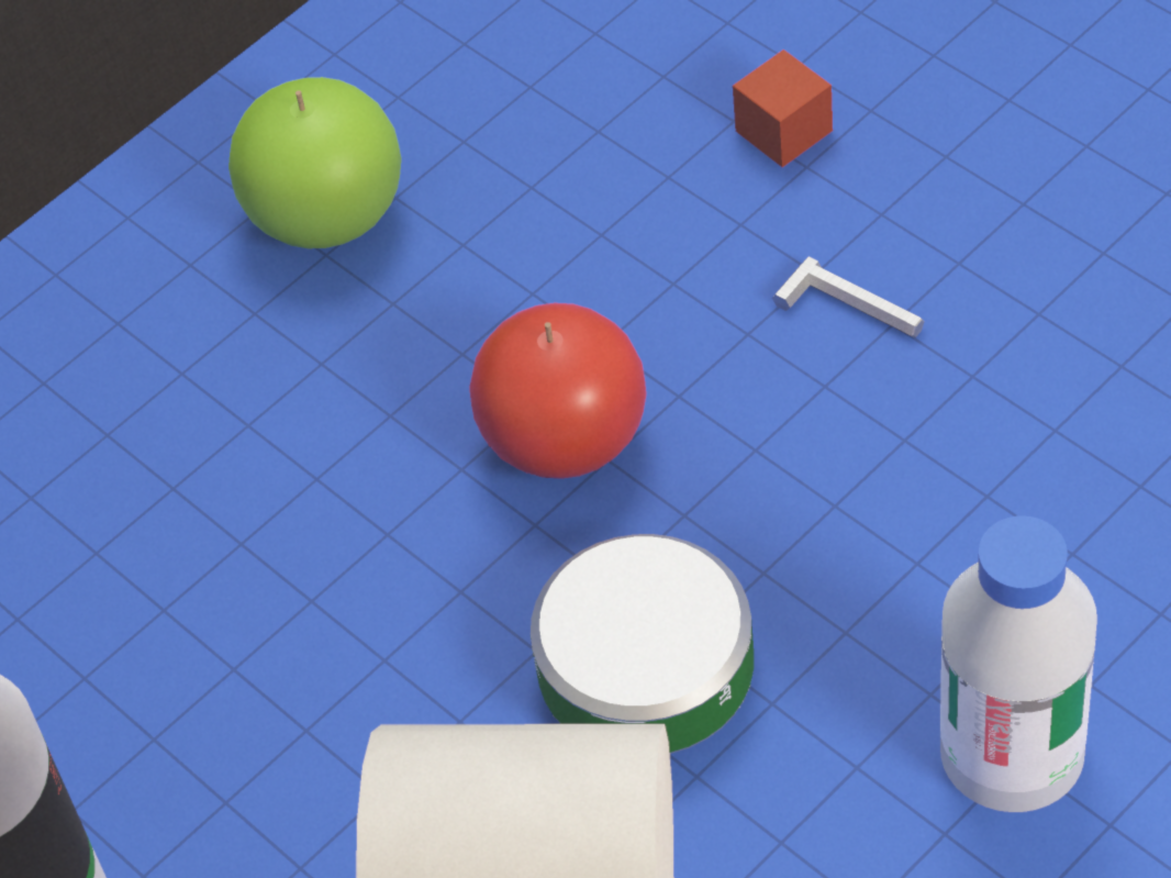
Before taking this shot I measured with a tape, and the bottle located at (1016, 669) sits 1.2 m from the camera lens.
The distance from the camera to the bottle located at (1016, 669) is 1.2 m.
